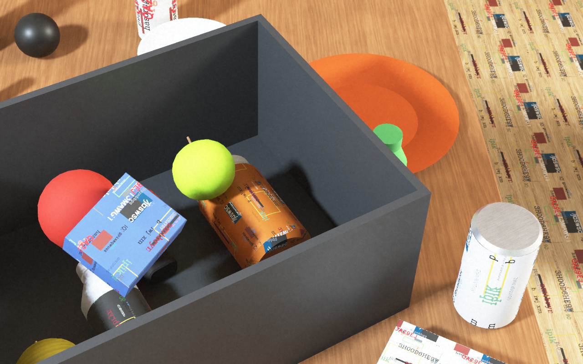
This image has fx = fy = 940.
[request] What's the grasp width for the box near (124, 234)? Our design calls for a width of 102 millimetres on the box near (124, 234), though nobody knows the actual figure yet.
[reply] About 86 millimetres.
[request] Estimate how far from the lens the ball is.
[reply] About 1165 millimetres.
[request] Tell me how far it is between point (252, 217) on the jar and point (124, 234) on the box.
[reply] About 159 millimetres.
